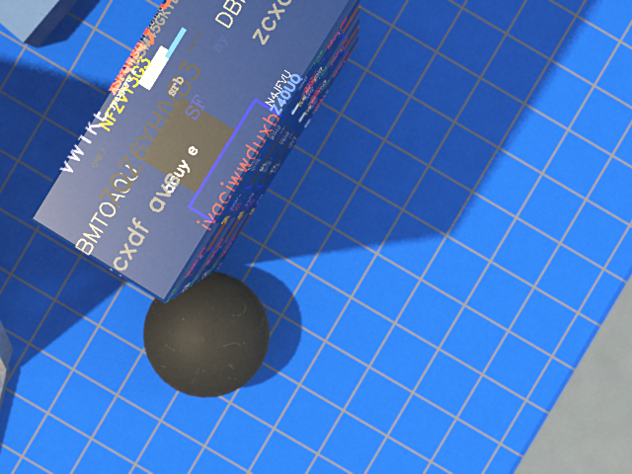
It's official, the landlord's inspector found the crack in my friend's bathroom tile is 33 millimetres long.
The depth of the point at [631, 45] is 678 millimetres.
